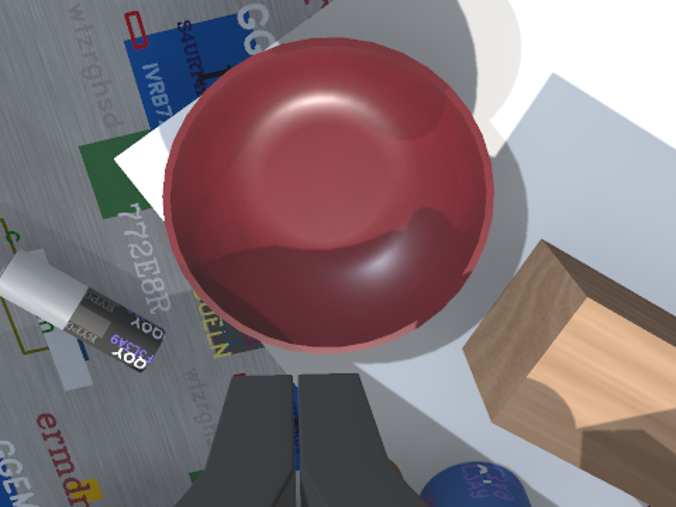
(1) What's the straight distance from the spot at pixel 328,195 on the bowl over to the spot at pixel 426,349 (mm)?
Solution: Approx. 86 mm.
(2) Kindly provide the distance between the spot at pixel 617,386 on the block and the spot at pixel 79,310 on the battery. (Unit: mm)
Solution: Approx. 214 mm.
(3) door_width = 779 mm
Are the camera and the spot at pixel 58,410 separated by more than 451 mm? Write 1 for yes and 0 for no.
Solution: 0
